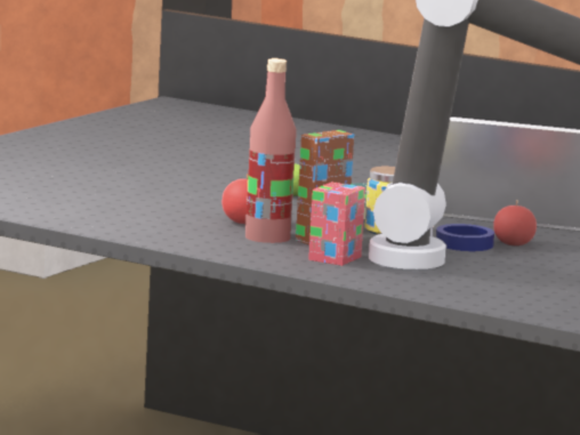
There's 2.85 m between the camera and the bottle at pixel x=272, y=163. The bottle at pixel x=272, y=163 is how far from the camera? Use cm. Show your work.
Depth = 285.0 cm (as stated)
Answer: 285.0 cm
